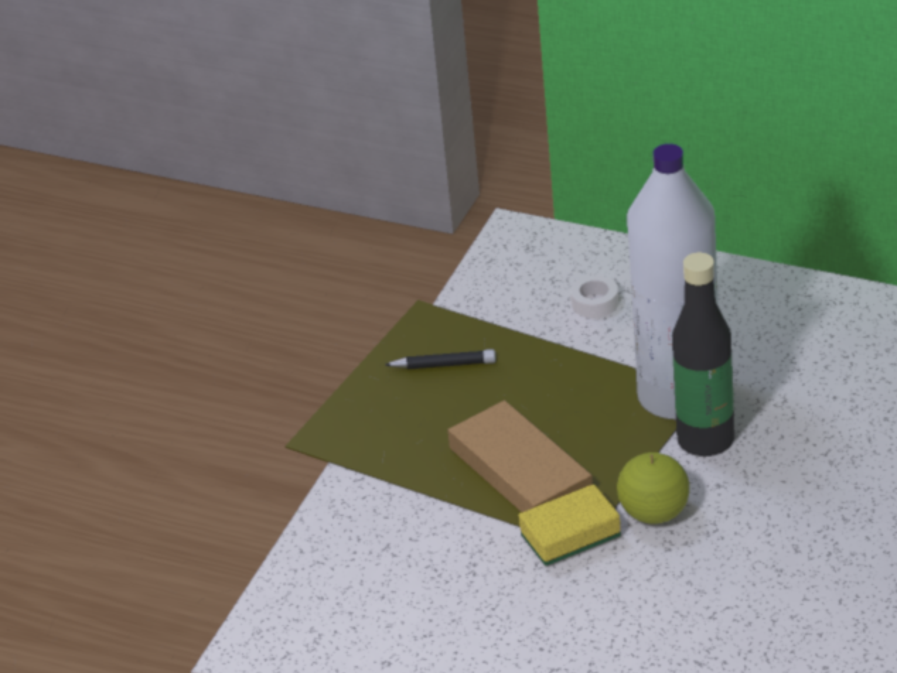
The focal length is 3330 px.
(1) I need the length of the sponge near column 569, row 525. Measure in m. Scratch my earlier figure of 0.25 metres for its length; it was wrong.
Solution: 0.09
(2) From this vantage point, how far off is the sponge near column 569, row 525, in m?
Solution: 3.3
